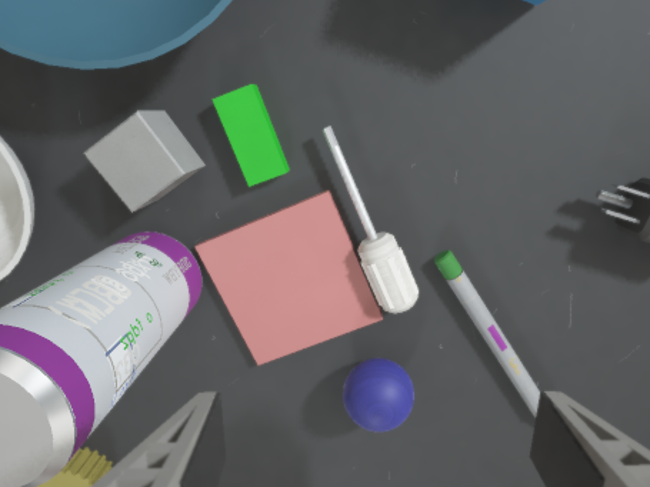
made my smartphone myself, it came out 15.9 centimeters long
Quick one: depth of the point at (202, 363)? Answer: ~28.5 centimeters
